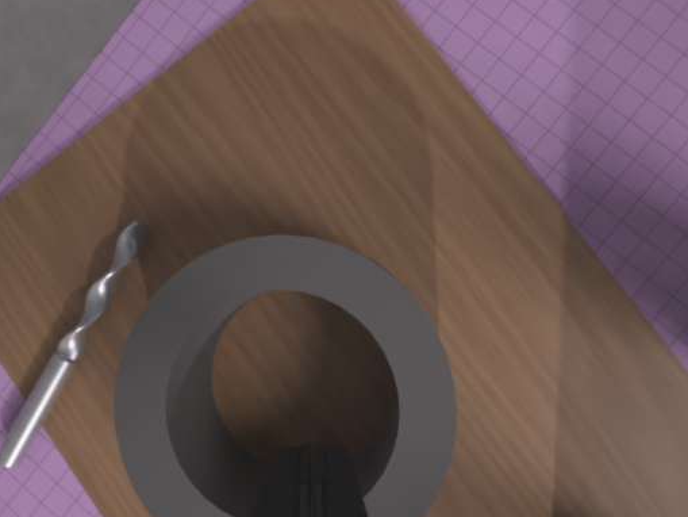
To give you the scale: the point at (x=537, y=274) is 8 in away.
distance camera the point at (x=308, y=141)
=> 8 in.
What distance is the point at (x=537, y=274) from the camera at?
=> 8 in.
